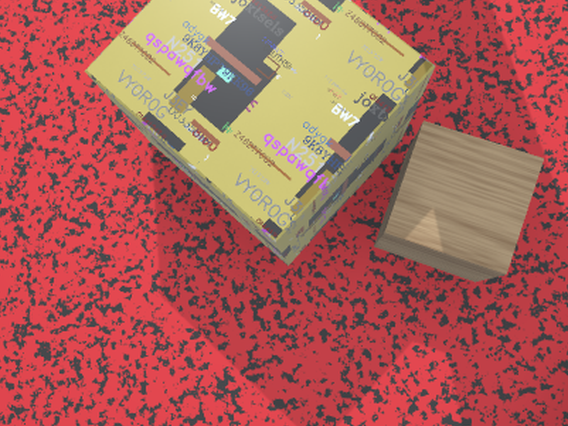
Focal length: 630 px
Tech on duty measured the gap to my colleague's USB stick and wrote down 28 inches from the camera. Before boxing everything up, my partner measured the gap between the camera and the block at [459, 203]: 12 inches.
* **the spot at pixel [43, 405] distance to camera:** 14 inches
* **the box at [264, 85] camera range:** 10.3 inches
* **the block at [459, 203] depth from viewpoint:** 12 inches
